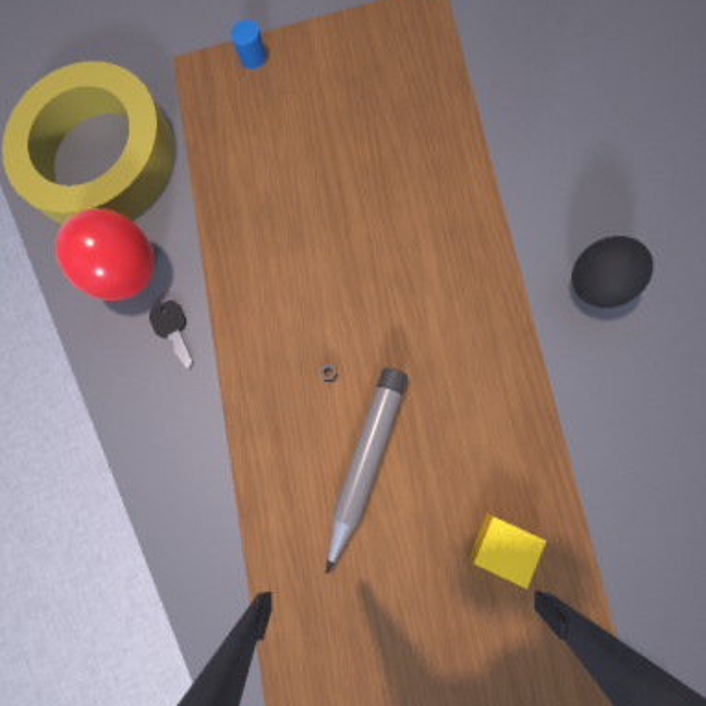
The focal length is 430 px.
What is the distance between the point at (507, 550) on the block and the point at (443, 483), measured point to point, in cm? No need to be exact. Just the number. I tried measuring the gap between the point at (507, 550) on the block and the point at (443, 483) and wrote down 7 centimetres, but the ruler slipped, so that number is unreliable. 5
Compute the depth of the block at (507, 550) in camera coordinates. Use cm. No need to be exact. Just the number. 23
